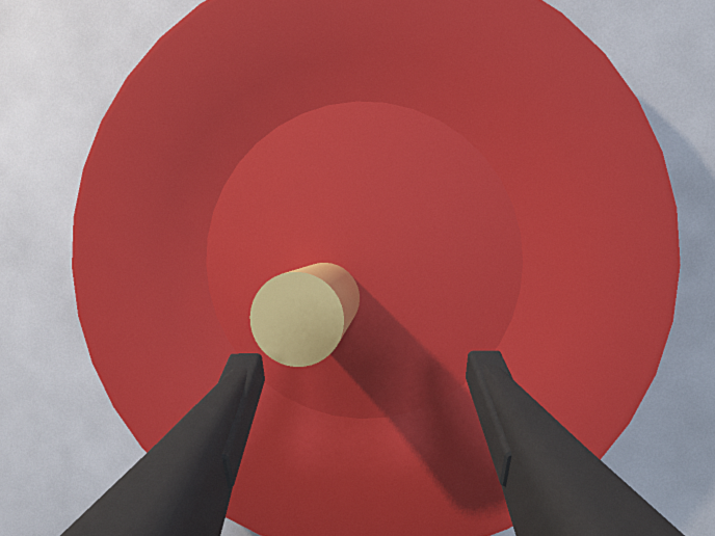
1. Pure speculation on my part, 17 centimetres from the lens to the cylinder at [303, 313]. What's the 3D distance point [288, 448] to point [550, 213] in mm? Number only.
162
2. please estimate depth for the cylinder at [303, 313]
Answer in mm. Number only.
153
